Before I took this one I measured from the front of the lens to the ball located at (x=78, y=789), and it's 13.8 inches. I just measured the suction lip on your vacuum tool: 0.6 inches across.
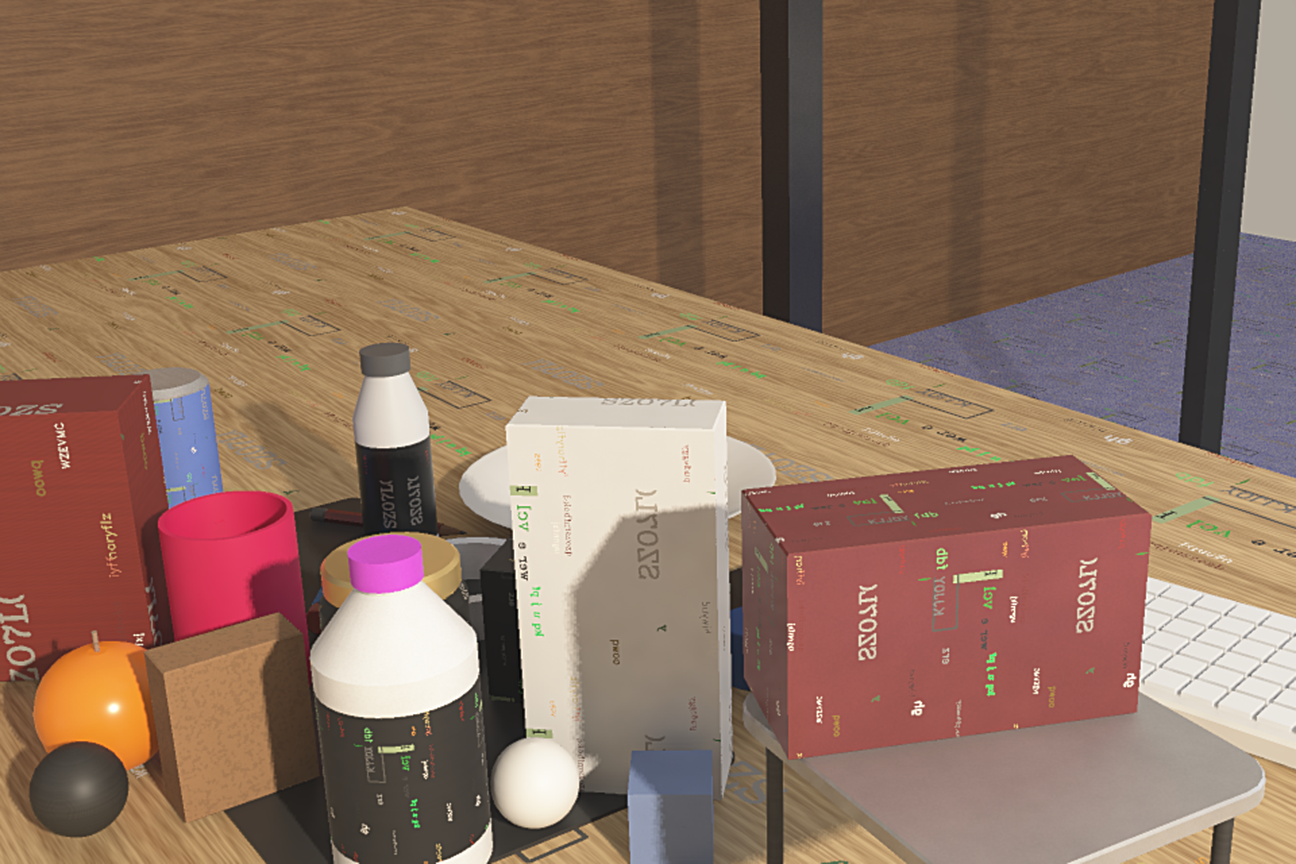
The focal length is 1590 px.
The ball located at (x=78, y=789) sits 13.8 inches from the camera.
